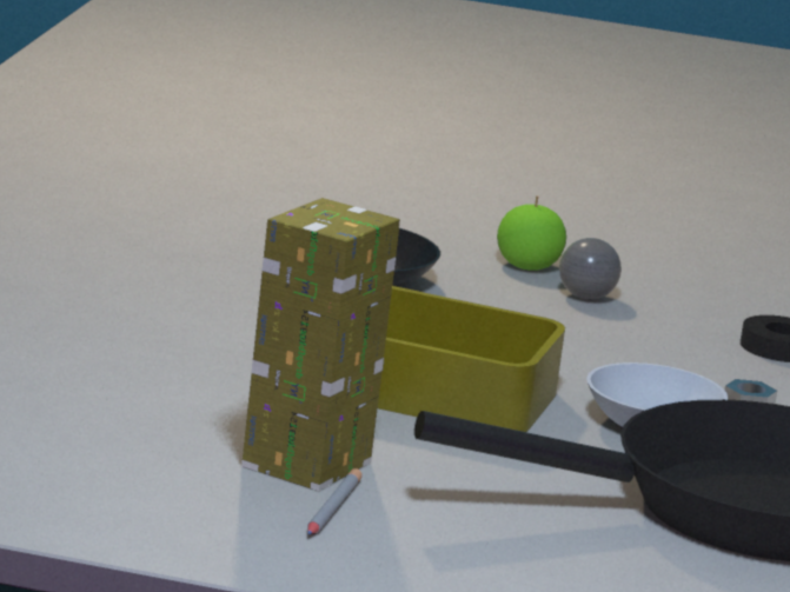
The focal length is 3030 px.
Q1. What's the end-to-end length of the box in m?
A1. about 0.21m

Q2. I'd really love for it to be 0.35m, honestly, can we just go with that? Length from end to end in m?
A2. about 0.21m

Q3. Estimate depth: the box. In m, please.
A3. about 2.24m

